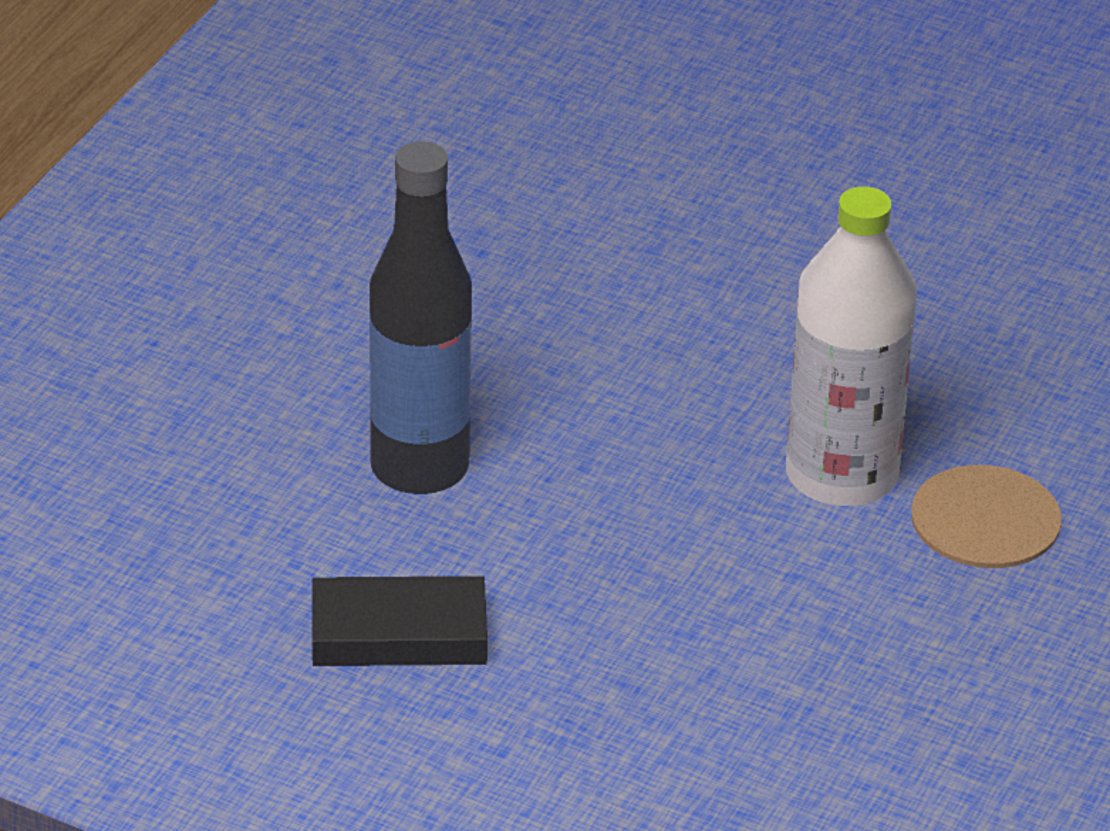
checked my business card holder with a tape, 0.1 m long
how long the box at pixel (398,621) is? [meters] 0.1 m
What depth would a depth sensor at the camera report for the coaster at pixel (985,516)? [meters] 2.7 m
